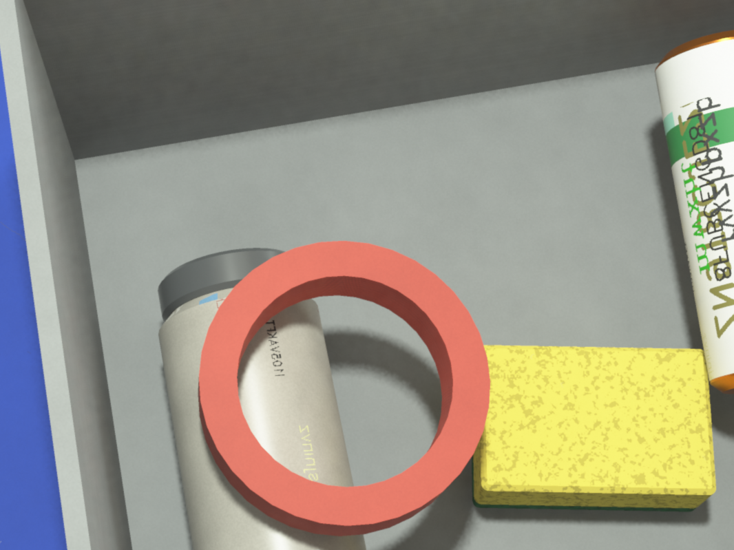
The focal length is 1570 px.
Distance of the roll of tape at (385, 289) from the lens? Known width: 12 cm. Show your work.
Actual span ≈ 12.0 cm, as given
Opposite edges: (235, 285), (445, 488)
Span in pixels = sqrt((445 - 235)^2 + (488 - 285)^2) = 292 px
Distance from the camera = focal length * actual span / span in pixels = 1570 * 12.0 / 292 = 64.5 cm
